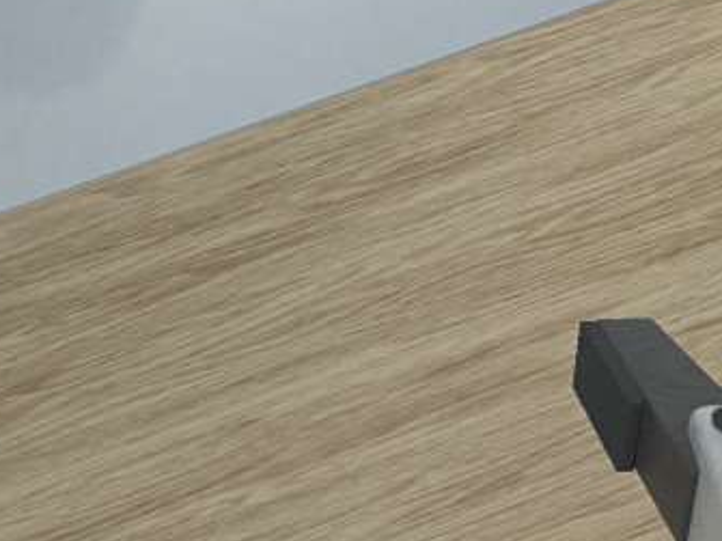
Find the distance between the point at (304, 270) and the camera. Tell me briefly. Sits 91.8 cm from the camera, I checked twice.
Seen from the camera, the point at (304, 270) lies at a depth of 91.8 cm.
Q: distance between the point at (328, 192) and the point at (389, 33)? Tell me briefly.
Measured in 3D, the distance from the point at (328, 192) to the point at (389, 33) is 59.6 cm.
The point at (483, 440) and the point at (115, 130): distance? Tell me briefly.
The distance from the point at (483, 440) to the point at (115, 130) is 76 cm.
